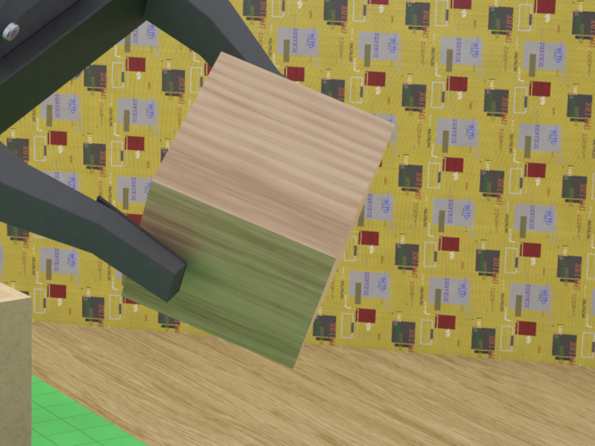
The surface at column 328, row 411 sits 413 centimeters from the camera.
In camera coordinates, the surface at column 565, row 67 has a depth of 433 centimeters.
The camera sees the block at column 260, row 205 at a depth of 52 centimeters.
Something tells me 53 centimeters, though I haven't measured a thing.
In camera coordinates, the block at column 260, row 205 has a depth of 52 centimeters.
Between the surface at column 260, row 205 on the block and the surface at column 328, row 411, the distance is 363 centimeters.
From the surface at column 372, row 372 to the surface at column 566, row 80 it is 71 centimeters.
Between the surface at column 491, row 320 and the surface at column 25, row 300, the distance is 349 centimeters.
